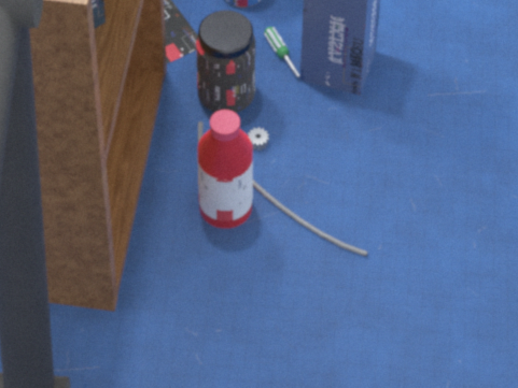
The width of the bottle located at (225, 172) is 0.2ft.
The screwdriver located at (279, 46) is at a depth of 8.2ft.
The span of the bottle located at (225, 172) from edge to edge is 0.2ft.
